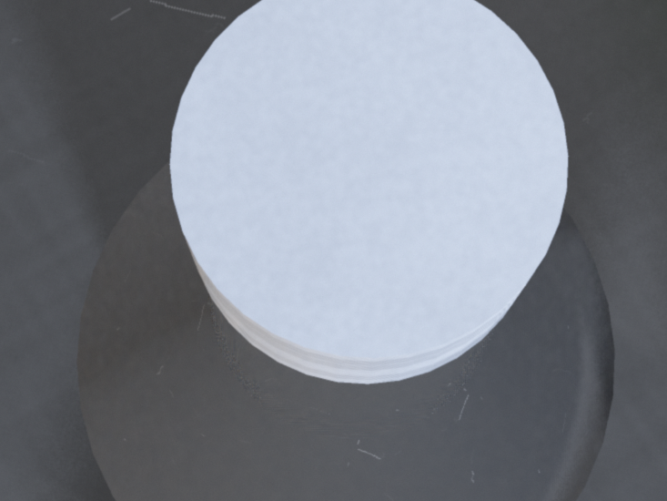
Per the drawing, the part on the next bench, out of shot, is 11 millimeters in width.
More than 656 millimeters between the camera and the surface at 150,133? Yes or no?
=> No
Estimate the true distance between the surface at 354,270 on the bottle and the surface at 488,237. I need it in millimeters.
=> 10 millimeters
